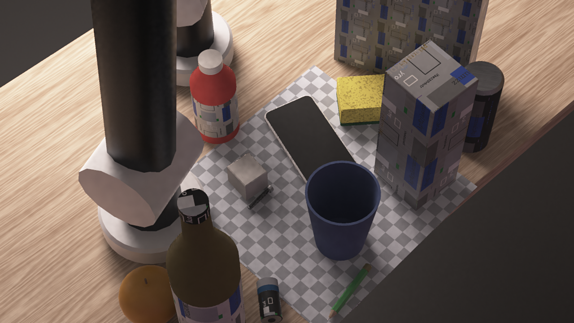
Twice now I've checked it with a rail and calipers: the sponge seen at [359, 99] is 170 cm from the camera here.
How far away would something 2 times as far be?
340 cm

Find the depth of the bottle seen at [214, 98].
160.6 cm

